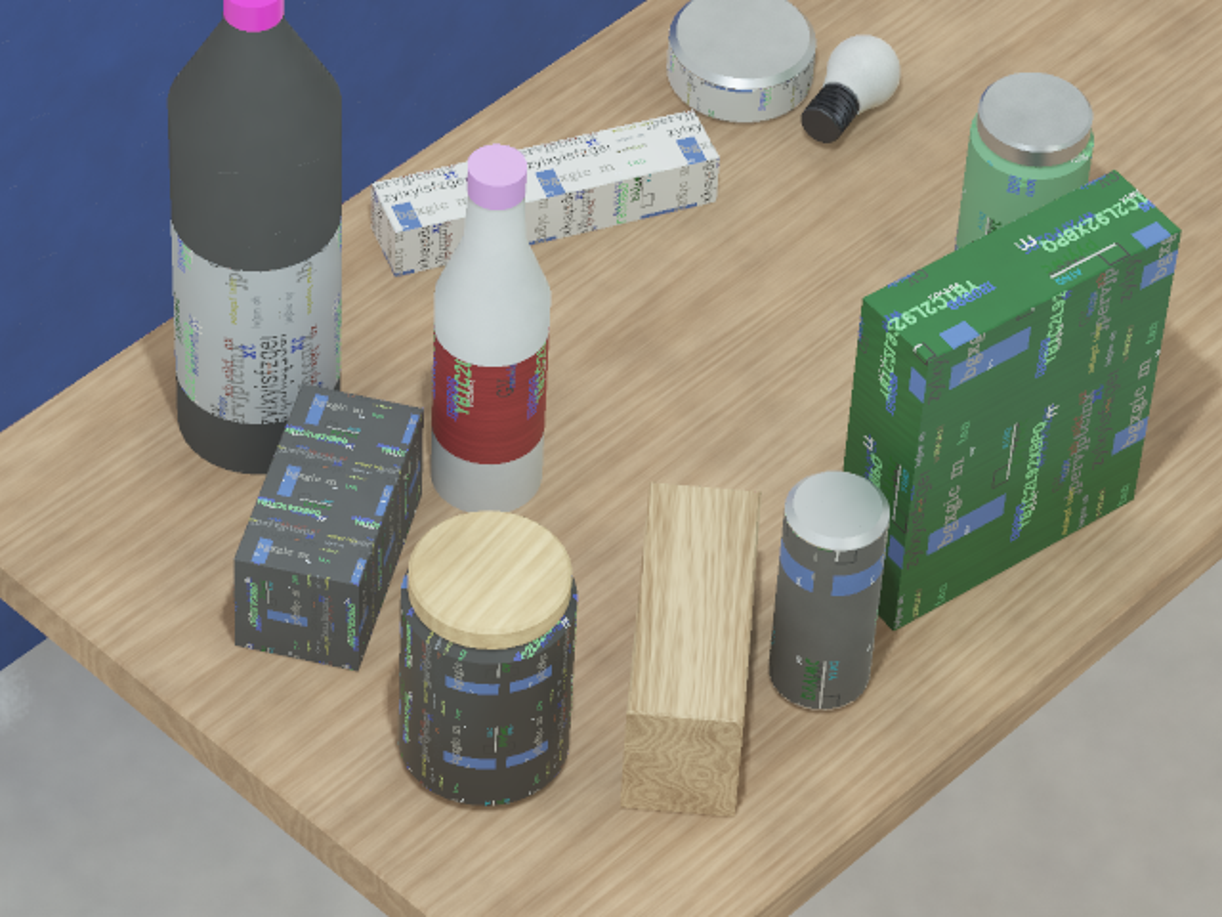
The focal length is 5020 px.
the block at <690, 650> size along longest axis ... 17 centimetres.
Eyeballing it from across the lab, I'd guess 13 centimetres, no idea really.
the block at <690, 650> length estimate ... 17 centimetres.
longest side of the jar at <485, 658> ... 15 centimetres.
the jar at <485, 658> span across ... 9 centimetres.
